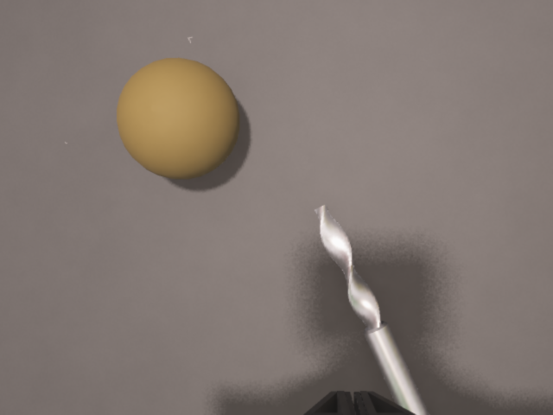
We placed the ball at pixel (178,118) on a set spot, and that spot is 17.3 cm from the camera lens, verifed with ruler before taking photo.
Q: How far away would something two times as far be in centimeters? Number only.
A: 34.6
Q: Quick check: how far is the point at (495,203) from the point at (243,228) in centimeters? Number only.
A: 11.1
